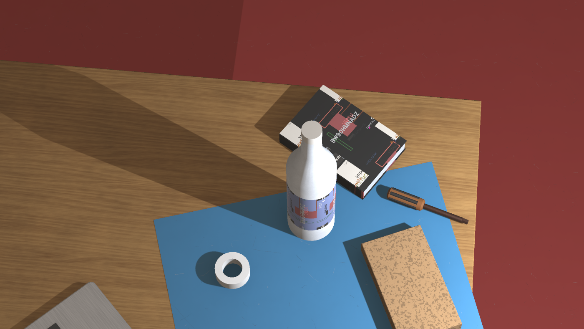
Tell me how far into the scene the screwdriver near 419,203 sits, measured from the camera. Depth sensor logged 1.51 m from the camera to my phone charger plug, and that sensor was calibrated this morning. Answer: 2.23 m
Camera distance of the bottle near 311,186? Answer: 2.06 m
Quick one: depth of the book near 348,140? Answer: 2.28 m
